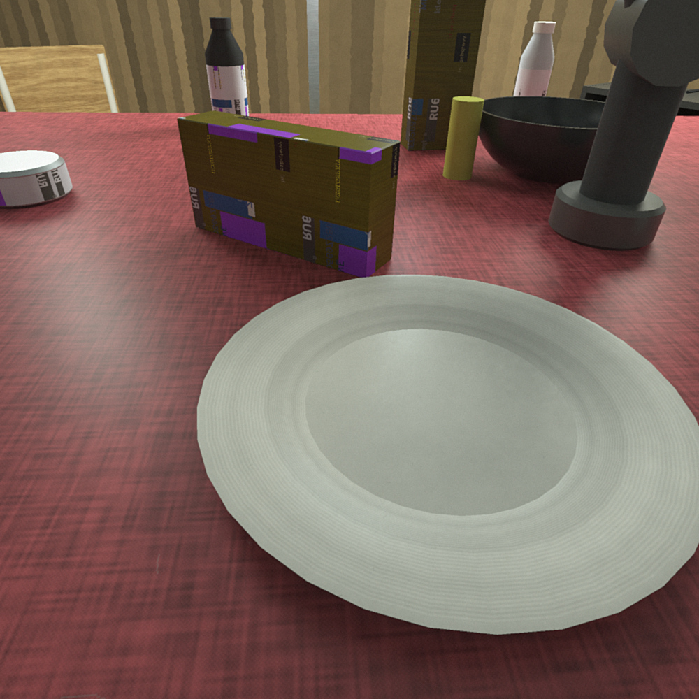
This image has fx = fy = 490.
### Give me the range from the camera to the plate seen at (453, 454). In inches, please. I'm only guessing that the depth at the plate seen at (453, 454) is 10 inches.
8.8

